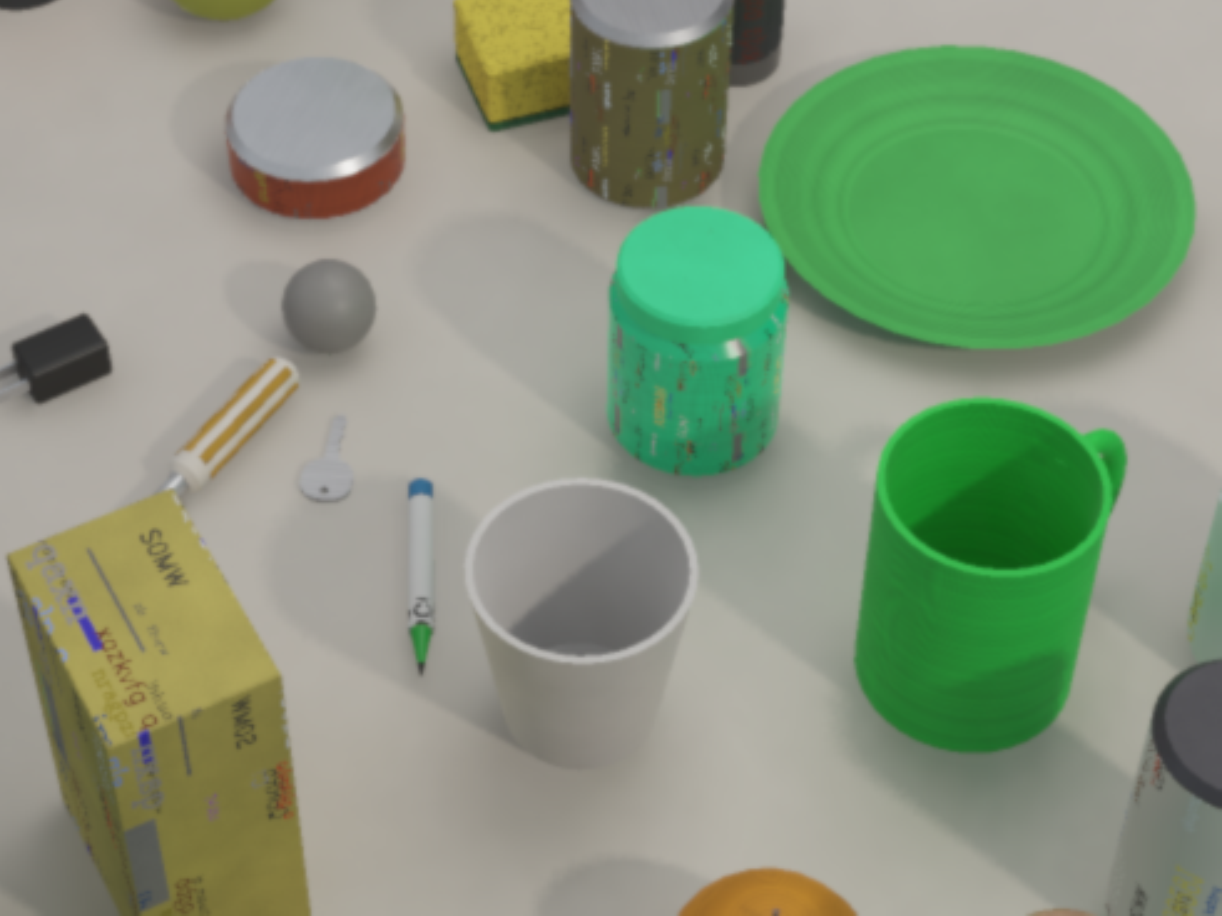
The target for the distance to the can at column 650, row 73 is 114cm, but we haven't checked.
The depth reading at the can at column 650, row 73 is 126.9cm.
